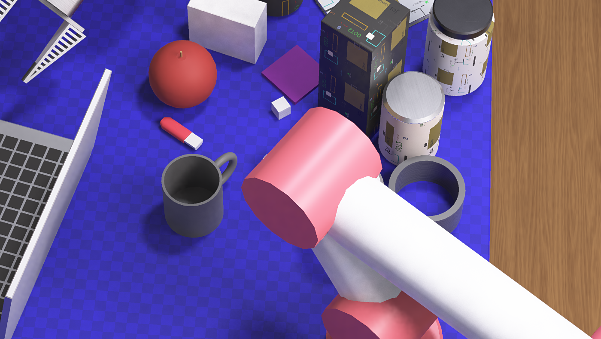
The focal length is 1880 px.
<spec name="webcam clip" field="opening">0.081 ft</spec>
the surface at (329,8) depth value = 7.9 ft
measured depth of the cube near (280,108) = 7.6 ft
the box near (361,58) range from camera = 7.1 ft
